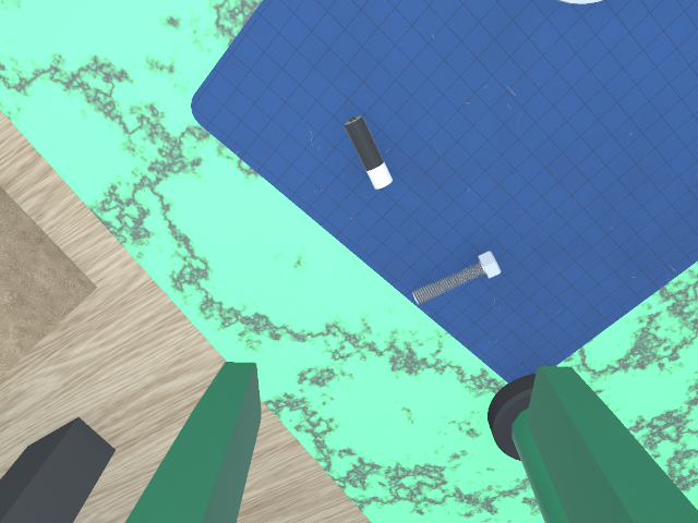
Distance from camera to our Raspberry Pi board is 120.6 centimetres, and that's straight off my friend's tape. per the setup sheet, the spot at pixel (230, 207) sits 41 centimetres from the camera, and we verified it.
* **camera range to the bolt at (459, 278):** 41.9 centimetres
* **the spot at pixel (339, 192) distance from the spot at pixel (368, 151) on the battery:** 4.7 centimetres
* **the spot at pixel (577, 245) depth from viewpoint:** 42.1 centimetres
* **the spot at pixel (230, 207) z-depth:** 41 centimetres
